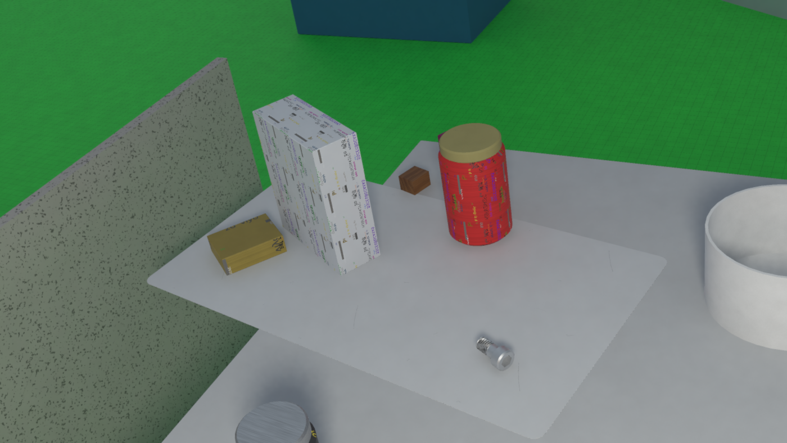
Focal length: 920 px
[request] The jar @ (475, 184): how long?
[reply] 15.3 cm
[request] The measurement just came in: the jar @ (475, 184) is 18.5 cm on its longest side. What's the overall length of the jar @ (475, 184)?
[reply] 18.5 cm
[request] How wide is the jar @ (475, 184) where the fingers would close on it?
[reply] 9.7 cm
